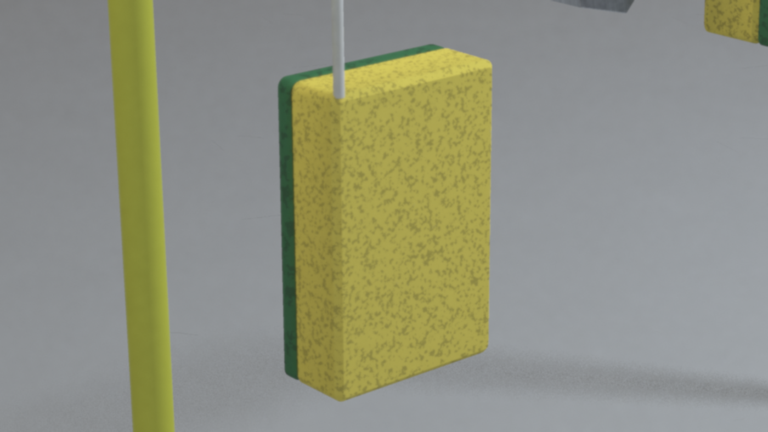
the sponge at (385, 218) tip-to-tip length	10.2 cm
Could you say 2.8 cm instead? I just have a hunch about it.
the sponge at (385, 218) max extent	10.2 cm
